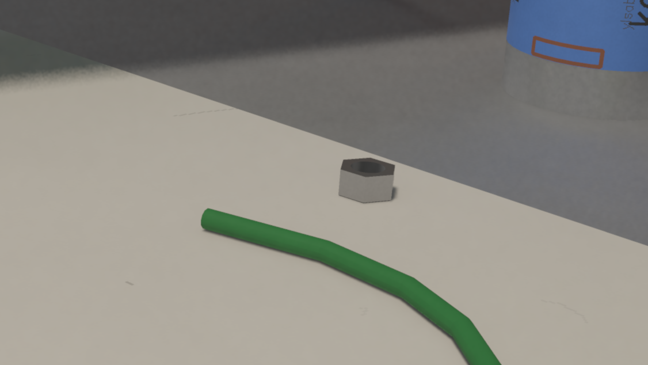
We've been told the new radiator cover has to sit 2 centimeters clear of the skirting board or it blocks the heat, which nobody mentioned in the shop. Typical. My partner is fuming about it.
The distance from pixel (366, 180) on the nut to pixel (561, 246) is 4.9 centimeters.
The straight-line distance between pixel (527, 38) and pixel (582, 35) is 1.9 centimeters.
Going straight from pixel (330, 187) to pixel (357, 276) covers 5.6 centimeters.
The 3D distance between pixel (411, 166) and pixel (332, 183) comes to 2.8 centimeters.
